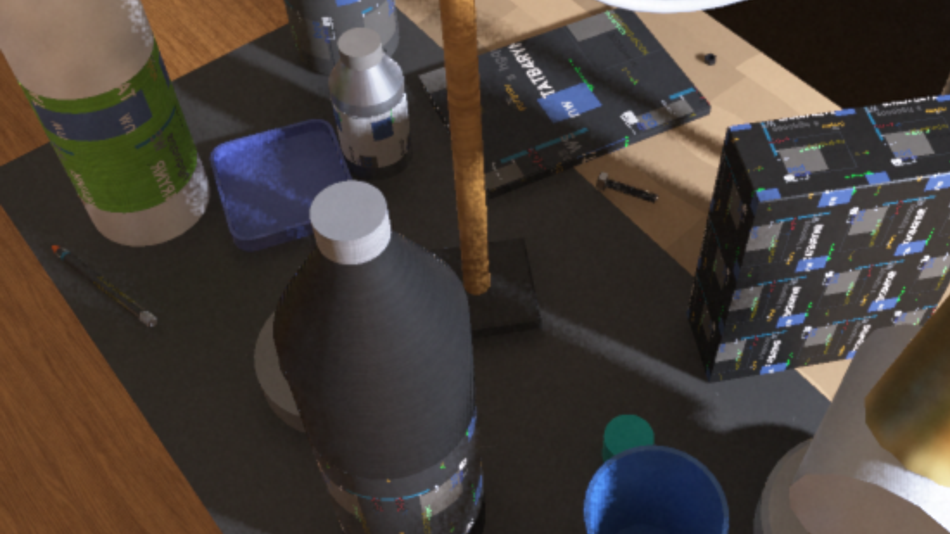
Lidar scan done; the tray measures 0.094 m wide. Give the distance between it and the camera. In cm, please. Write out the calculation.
Physical span ≈ 9.4 cm (given)
Edges: (221, 202), (346, 167)
Span in the image = √((346 - 221)² + (202 - 167)²) = 130 px
Focal length ≈ 1070 px
Depth = focal length · physical span / span in the image = 1070 · 9.4 / 130 = 77.4 cm
